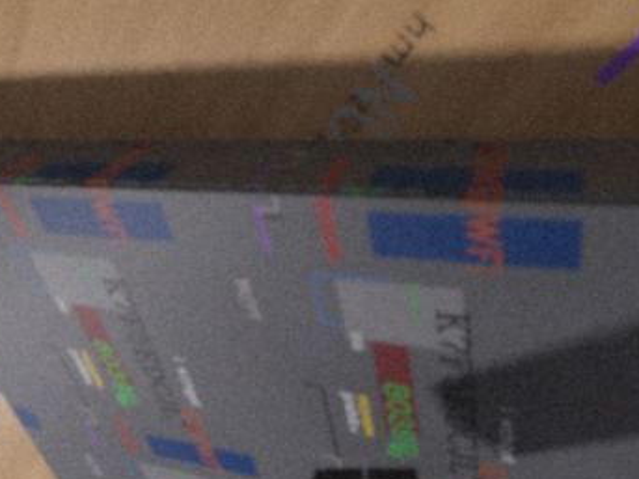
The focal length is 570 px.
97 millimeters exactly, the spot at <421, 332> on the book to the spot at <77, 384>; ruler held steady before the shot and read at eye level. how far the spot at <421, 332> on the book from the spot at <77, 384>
97 millimeters

